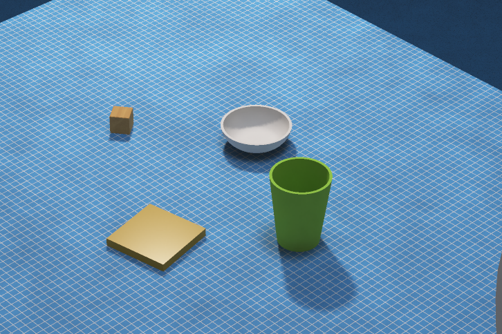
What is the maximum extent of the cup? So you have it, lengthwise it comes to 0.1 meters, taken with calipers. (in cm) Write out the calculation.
Physical size ≈ 10.0 cm (as stated)
There's nothing to calculate: the length is 10.0 cm.
